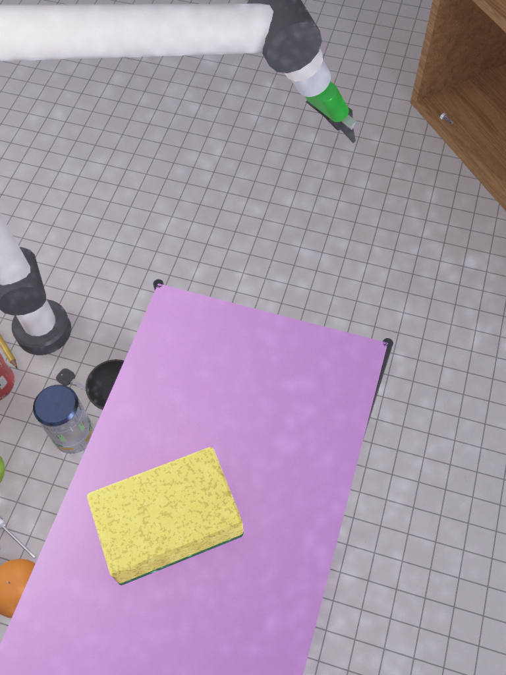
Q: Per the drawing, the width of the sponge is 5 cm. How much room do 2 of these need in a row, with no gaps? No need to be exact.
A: It works out to 10 cm.
